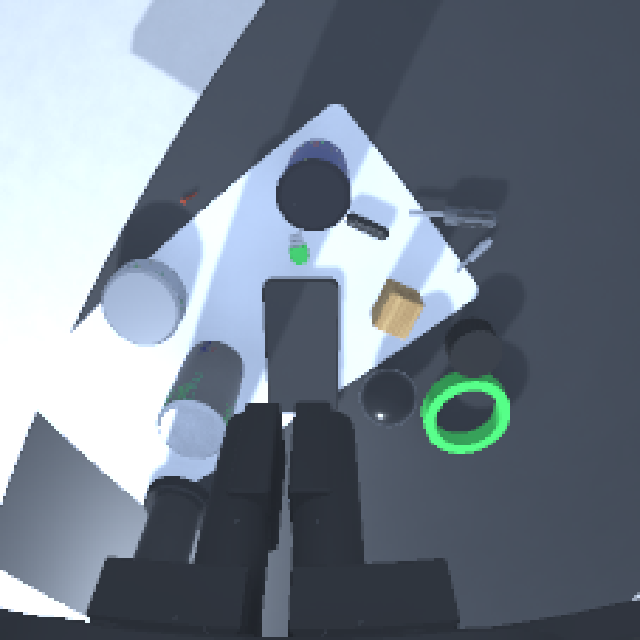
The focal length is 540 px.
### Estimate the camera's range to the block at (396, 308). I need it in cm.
roughly 50.2cm

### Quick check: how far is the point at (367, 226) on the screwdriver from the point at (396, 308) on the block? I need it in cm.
roughly 8.1cm

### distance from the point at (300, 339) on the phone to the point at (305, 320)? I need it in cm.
roughly 2.3cm

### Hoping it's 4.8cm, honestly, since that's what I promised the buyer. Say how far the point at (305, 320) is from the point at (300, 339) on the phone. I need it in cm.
roughly 2.3cm

